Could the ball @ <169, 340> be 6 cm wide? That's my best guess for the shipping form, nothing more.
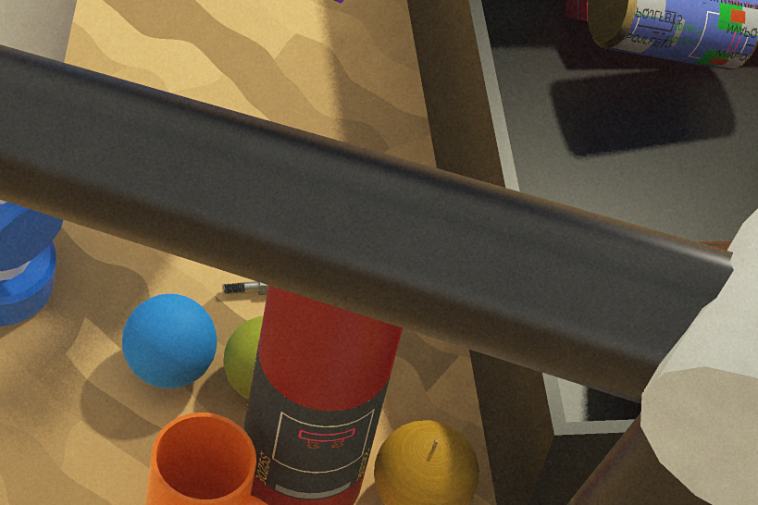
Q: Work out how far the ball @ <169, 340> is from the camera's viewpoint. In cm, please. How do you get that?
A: Real span ≈ 6.4 cm
Opposite edges: (136, 373), (202, 308)
Span in the image = √((202 - 136)² + (373 - 308)²) = 93 px
Focal length ≈ 2410 px
Depth = focal length × real span / span in the image = 2410 × 6.4 / 93 = 165.8 cm
